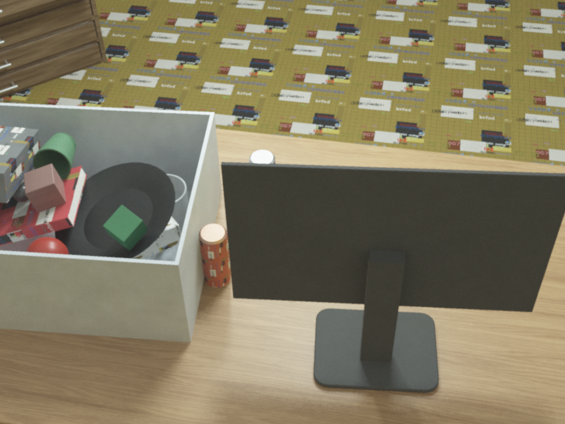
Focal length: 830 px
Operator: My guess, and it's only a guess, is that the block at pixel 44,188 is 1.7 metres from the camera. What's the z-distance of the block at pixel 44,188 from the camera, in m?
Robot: approx. 1.53 metres
